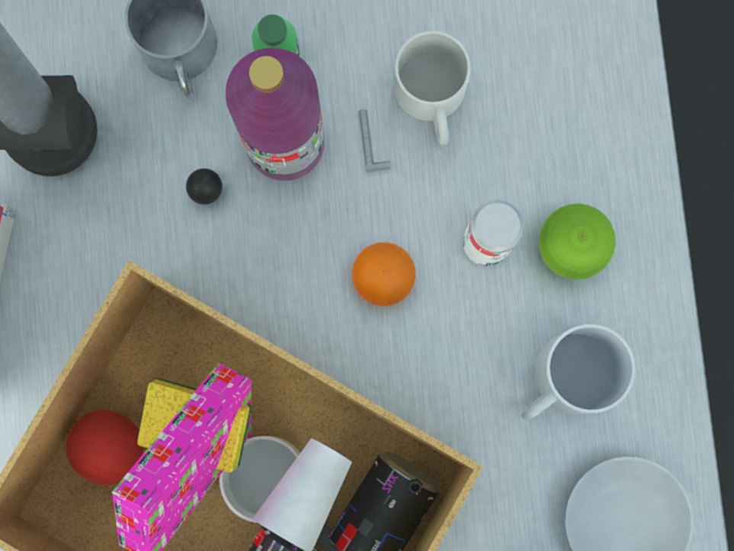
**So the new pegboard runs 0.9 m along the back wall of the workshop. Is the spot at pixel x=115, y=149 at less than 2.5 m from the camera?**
Yes.

